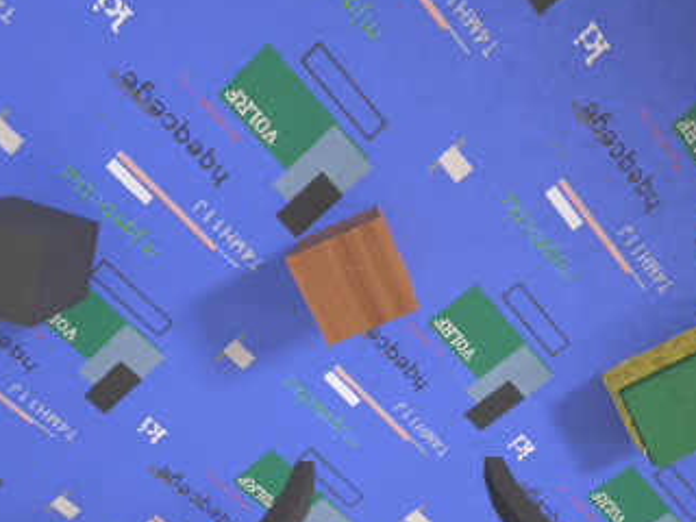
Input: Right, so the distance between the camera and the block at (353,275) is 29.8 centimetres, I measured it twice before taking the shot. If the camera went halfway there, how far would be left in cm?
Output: 14.9 centimetres
